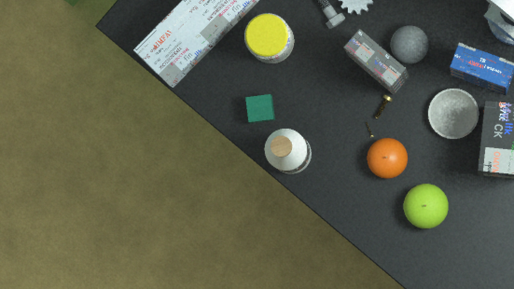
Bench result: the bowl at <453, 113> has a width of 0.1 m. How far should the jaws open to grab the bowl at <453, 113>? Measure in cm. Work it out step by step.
Real size = 10.0 cm (as stated)
There's nothing to calculate: the width is 10.0 cm.
